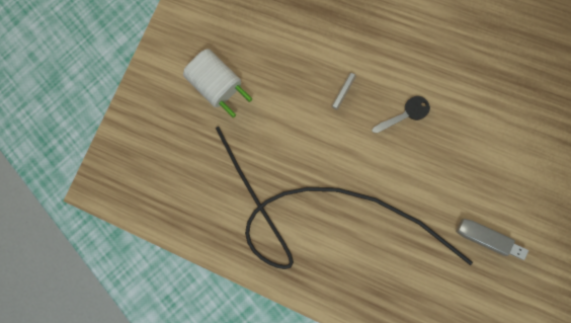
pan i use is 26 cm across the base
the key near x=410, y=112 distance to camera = 40.9 cm.
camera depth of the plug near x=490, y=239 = 38 cm.
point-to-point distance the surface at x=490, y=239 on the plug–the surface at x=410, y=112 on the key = 11.5 cm.
